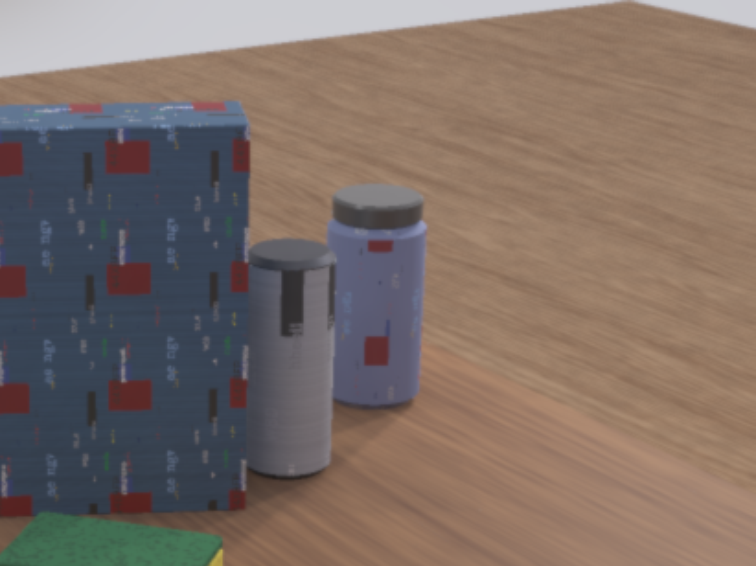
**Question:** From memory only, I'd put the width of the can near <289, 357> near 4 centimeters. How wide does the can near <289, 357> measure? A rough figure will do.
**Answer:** 5 centimeters

